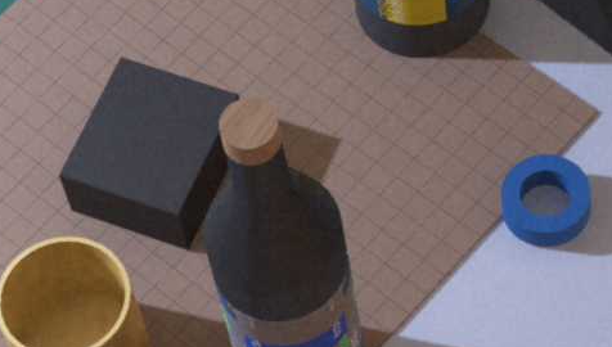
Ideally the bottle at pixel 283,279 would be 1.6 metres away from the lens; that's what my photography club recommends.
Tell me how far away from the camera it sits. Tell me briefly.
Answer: The bottle at pixel 283,279 has a depth from the camera of 1.4 metres.
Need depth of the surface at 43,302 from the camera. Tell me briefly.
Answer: Measured from the camera, the surface at 43,302 is 1.61 metres away.
